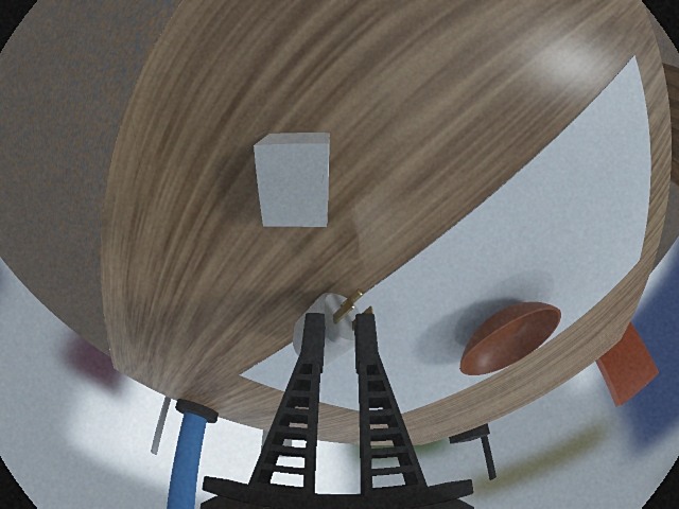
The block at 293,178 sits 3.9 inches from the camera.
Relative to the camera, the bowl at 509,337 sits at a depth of 9.1 inches.
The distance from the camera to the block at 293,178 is 3.9 inches.
